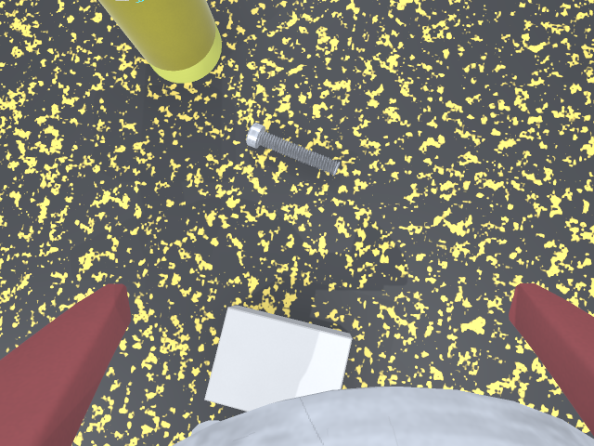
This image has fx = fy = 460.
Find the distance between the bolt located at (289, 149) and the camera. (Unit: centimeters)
23.5 centimeters
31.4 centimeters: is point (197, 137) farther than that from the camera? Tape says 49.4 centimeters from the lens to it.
Yep
